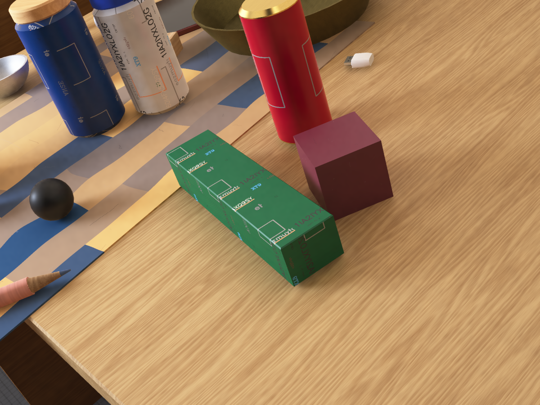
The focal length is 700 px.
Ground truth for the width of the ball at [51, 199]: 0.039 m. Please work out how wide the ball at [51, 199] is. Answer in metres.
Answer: 0.039
